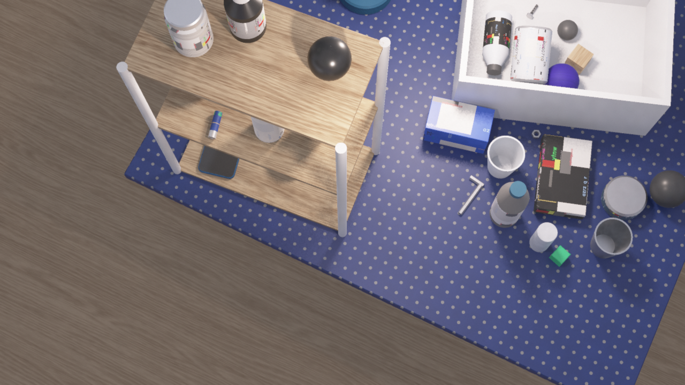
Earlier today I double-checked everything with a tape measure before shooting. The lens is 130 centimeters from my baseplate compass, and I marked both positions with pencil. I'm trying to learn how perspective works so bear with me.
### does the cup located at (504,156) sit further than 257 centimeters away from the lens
no

